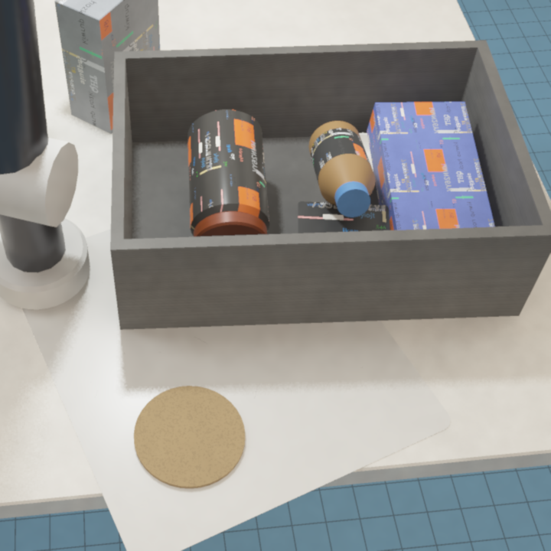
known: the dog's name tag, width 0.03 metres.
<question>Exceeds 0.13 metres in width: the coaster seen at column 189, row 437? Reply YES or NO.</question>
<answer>NO</answer>
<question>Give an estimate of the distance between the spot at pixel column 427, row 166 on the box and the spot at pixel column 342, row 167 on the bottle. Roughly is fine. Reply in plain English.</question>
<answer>Straight-line distance, the spot at pixel column 427, row 166 on the box to the spot at pixel column 342, row 167 on the bottle: 0.1 metres.</answer>
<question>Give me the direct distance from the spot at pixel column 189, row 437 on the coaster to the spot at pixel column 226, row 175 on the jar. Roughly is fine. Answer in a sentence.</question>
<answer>Taking depth into account, the spot at pixel column 189, row 437 on the coaster and the spot at pixel column 226, row 175 on the jar are 0.24 metres apart.</answer>
